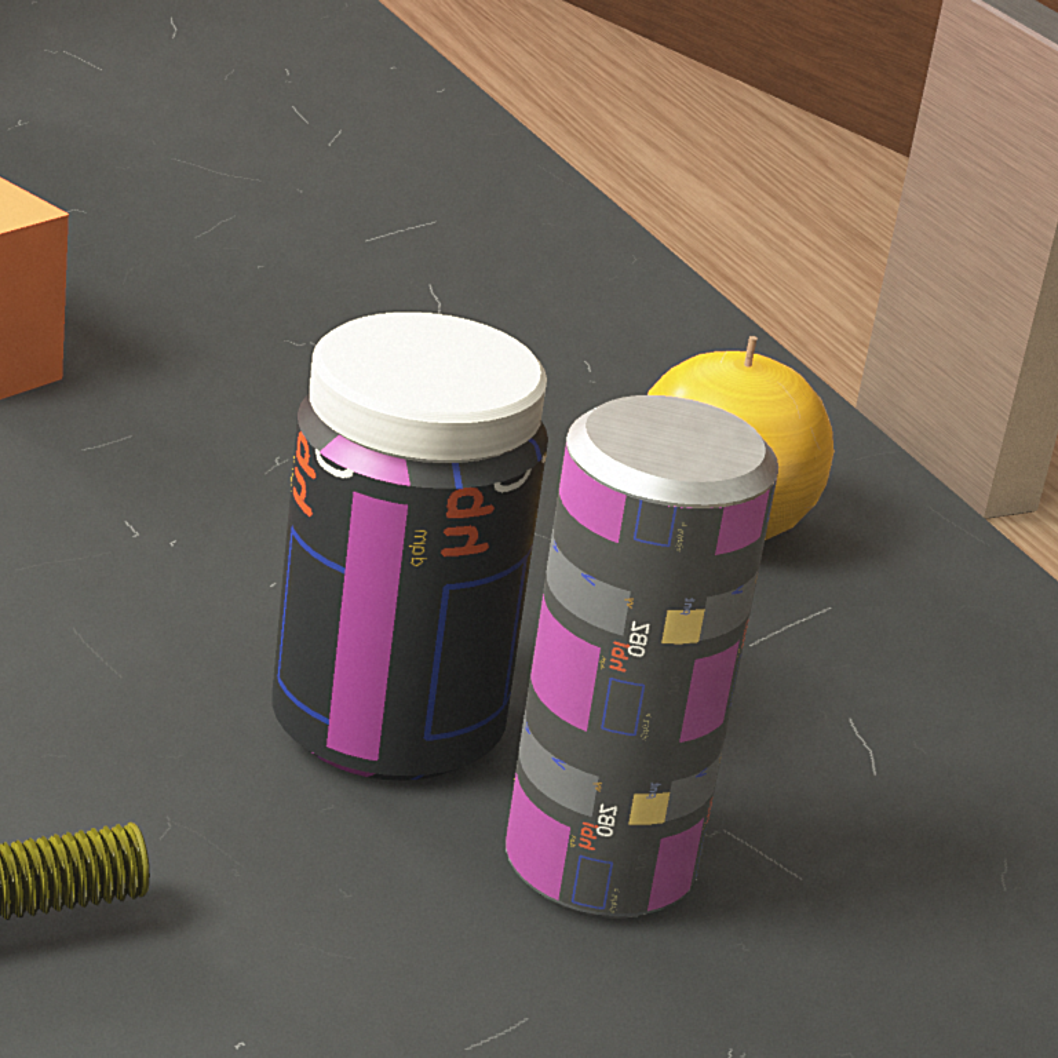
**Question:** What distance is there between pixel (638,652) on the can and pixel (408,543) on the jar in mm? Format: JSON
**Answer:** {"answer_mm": 77}

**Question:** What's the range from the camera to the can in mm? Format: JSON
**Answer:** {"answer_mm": 631}

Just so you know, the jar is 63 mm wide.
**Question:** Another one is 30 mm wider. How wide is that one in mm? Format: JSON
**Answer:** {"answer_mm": 93}

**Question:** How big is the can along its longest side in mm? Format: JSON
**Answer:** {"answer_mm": 130}

